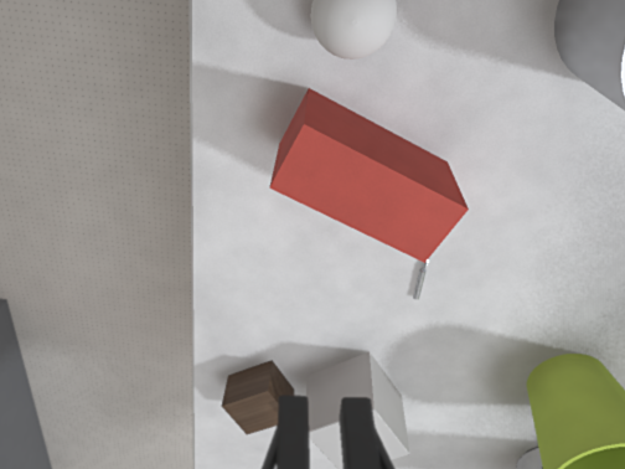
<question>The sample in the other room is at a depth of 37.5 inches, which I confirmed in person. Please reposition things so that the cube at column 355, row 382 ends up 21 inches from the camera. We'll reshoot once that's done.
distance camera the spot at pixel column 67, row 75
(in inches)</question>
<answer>About 41.5 inches.</answer>
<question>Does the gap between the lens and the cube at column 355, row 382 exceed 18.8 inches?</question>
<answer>No</answer>
